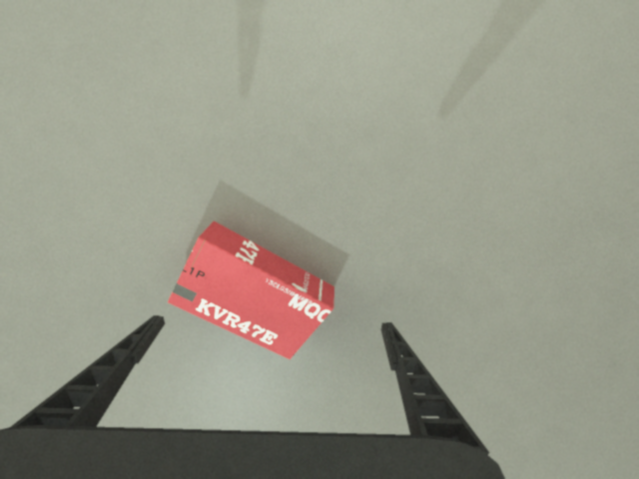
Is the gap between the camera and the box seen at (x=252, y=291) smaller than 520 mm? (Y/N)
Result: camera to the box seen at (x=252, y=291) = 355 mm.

Y

